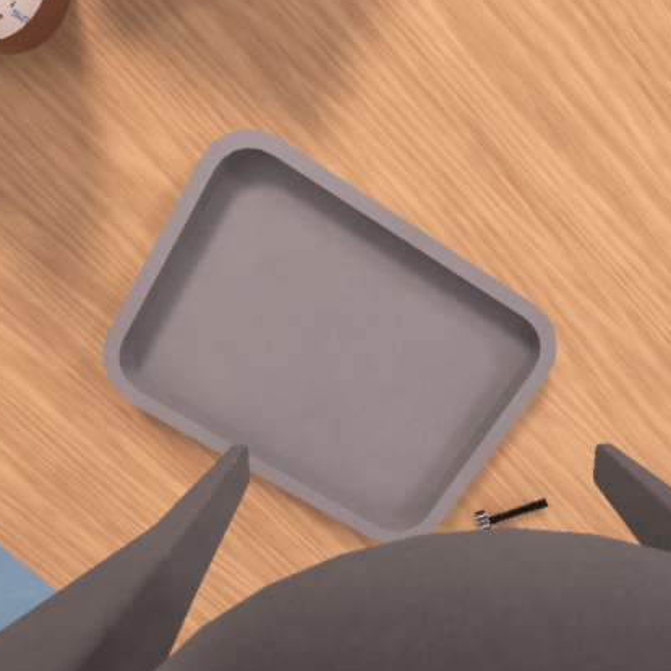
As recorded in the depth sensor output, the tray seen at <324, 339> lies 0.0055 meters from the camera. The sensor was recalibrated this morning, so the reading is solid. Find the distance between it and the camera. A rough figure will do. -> Roughly 0.24 meters. The 0.0055 meters figure must have the wrong number or unit.
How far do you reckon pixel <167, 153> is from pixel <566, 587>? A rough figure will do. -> about 0.23 meters
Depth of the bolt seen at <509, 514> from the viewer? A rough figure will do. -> about 0.24 meters
